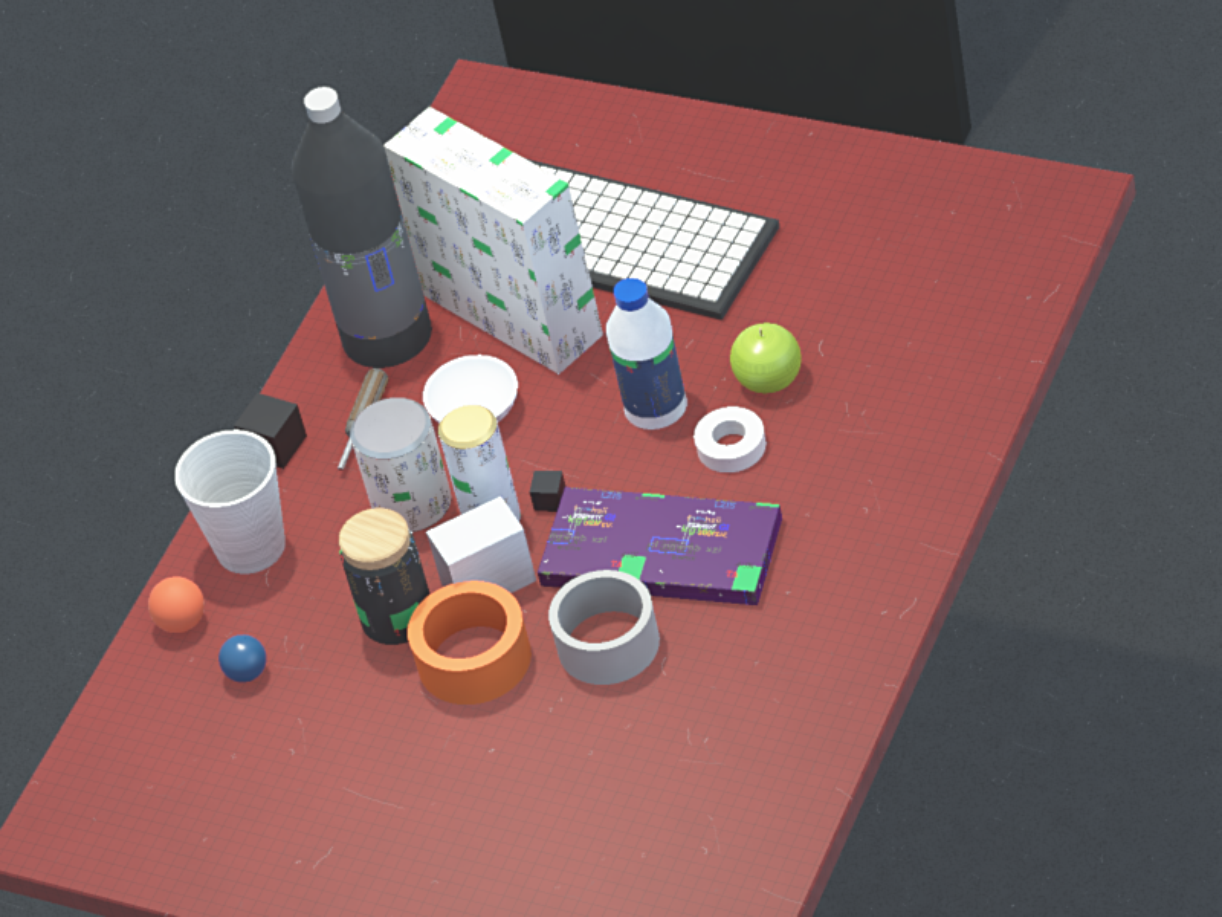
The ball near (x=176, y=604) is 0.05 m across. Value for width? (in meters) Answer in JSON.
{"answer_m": 0.05}
